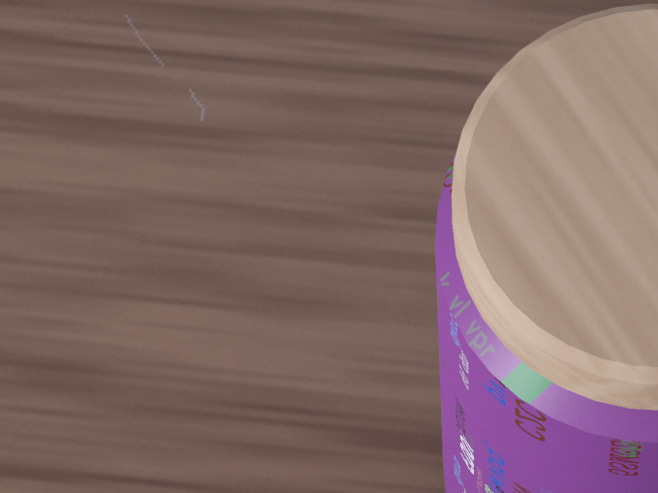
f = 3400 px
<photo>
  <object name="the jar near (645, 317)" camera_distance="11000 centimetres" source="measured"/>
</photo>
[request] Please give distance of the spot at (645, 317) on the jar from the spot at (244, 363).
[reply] About 16 centimetres.
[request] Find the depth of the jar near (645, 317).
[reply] That 11000 centimetres doesn't fit this picture. I'd estimate 50.6 centimetres.
